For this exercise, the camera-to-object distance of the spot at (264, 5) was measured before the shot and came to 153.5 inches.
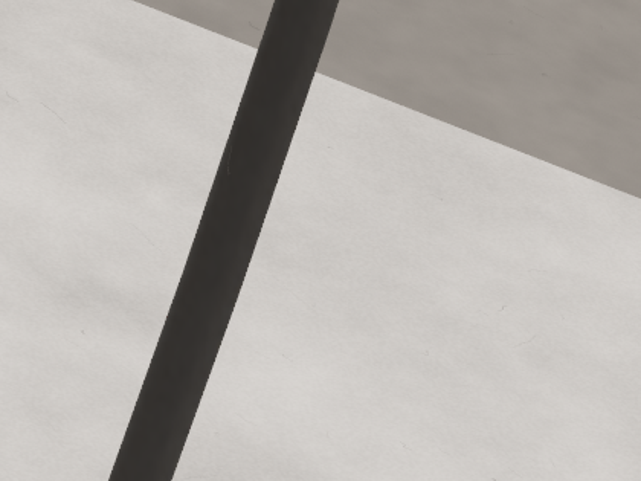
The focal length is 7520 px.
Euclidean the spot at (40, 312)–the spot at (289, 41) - 19.6 inches
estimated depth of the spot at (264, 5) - 153.5 inches
